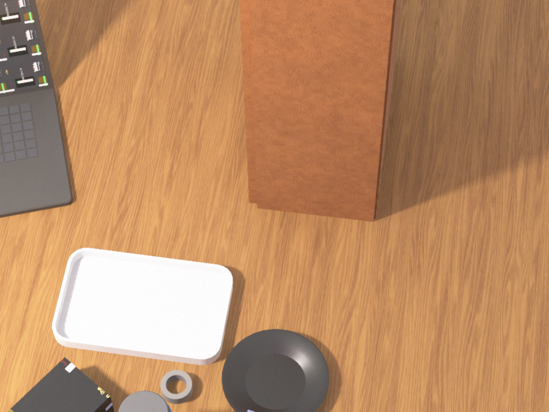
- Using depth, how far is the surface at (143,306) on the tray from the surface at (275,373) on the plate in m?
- A string stretched from the surface at (143,306) on the tray to the surface at (275,373) on the plate would measure 0.24 m.
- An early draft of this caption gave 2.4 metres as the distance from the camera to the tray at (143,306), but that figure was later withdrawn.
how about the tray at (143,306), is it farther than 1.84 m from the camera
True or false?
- True
